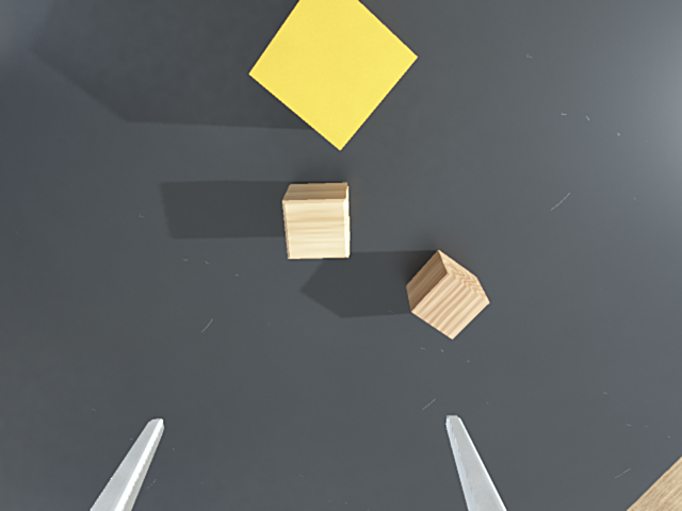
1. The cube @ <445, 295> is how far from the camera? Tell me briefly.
Measured from the camera, the cube @ <445, 295> is 24.3 centimeters away.
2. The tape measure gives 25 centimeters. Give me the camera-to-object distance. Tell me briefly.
The depth of the cube @ <445, 295> is 25 centimeters.
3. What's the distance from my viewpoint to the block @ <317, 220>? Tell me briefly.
The block @ <317, 220> sits 23.2 centimeters from the camera.
